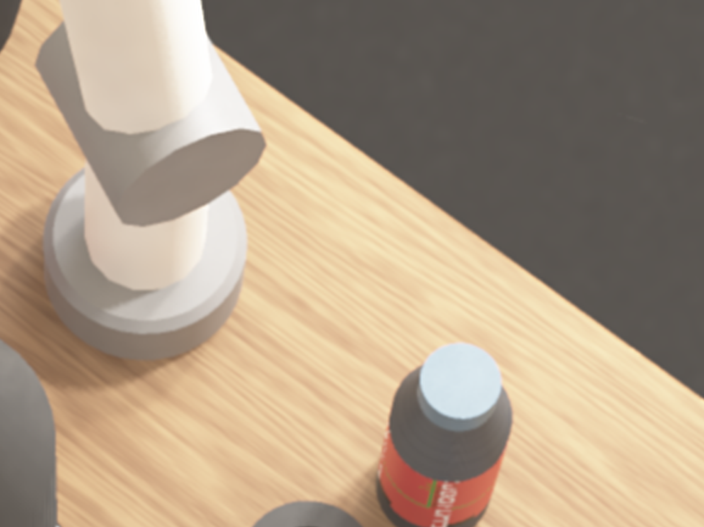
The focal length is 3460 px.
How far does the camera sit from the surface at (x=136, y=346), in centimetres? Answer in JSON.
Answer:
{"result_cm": 138}
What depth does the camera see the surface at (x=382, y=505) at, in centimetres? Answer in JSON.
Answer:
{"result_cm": 137}
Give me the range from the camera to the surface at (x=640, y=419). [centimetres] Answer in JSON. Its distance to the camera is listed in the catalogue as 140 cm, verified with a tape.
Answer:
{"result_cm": 140}
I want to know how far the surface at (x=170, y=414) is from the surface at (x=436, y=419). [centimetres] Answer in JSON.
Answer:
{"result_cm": 15}
